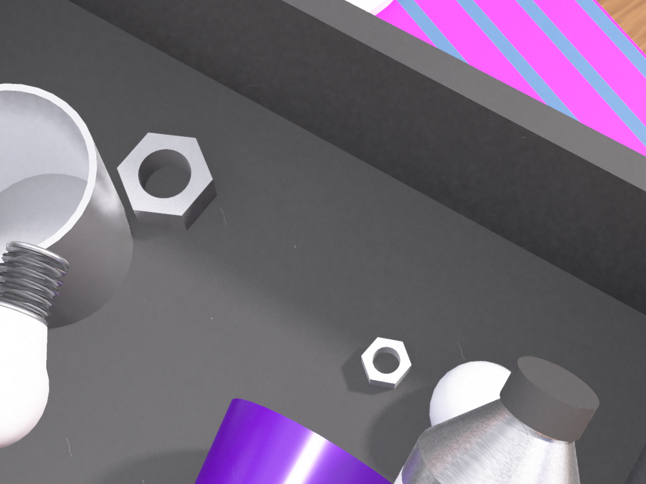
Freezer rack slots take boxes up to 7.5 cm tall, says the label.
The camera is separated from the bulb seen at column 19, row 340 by 48.8 cm.
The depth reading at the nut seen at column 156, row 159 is 62.3 cm.
